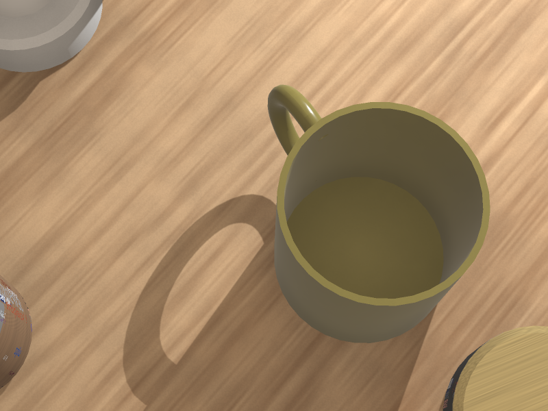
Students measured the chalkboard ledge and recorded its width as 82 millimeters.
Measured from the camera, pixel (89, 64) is 540 millimeters away.
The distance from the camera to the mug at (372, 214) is 513 millimeters.
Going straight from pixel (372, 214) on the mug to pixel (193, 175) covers 97 millimeters.
